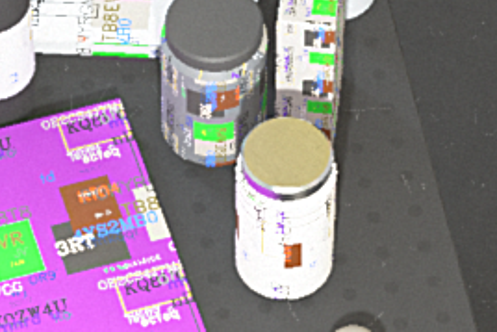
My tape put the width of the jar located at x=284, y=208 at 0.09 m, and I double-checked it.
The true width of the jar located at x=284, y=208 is 0.09 m.
